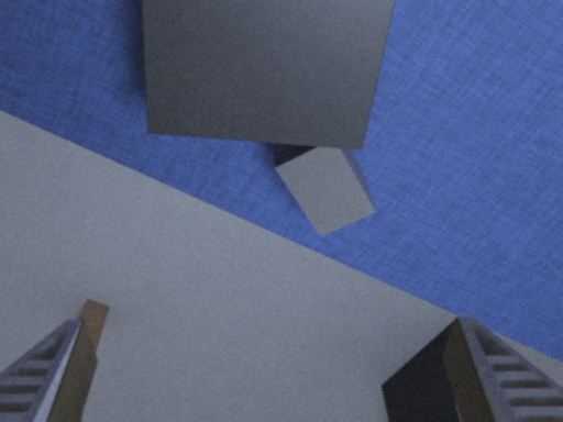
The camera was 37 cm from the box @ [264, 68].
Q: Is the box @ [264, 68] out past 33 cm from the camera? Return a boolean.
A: True
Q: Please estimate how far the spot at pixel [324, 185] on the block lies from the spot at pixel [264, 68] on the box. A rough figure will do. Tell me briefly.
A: I get 12 cm.
